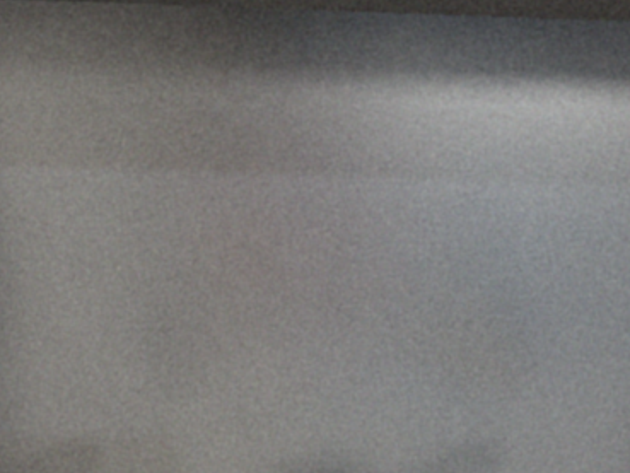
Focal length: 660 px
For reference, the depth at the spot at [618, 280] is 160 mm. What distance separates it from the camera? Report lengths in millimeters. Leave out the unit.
160
